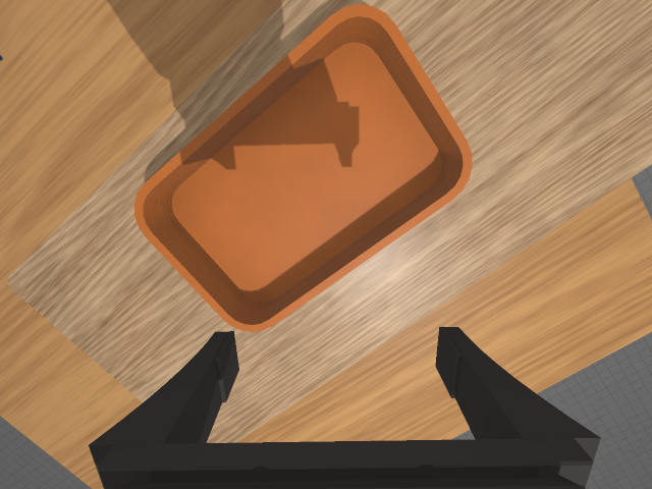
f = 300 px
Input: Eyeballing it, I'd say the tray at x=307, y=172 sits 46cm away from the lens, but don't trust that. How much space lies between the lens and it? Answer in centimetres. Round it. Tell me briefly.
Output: It's 27cm away.
